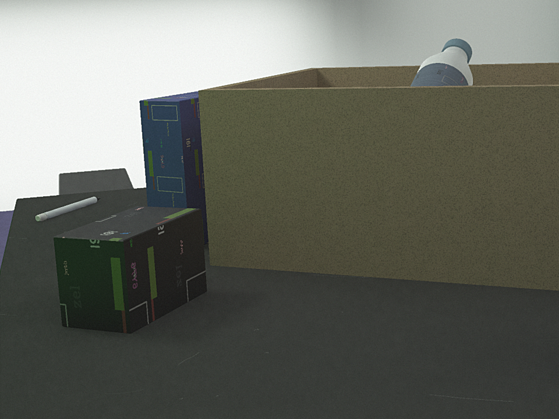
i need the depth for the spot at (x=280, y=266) The spot at (x=280, y=266) sits about 38.4in away.
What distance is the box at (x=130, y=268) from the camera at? The box at (x=130, y=268) sits about 31.7in away.
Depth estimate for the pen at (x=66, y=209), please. 51.4in, roughly.
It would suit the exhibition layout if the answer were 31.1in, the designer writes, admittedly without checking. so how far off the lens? Around 51.4in.
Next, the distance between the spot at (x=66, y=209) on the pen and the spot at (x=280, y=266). Somewhere around 16.9in.
